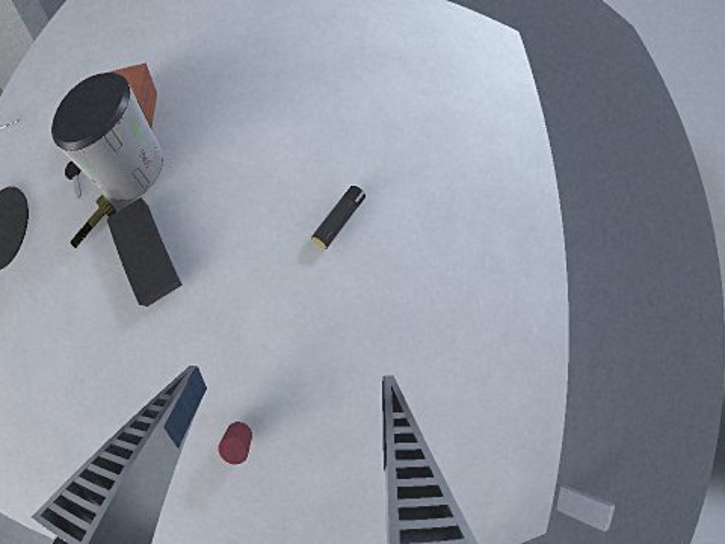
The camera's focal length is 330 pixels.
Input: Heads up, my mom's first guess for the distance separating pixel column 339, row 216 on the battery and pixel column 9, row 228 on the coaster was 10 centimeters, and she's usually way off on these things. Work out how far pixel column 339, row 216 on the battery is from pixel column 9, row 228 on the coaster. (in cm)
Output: 37.9 centimeters
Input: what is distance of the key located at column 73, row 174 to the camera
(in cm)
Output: 25.1 centimeters
